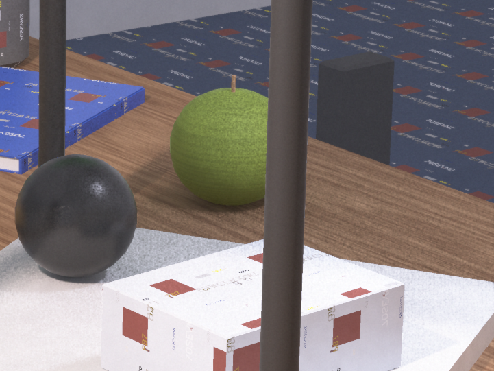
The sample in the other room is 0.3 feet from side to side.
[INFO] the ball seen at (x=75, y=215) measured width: 0.2 feet
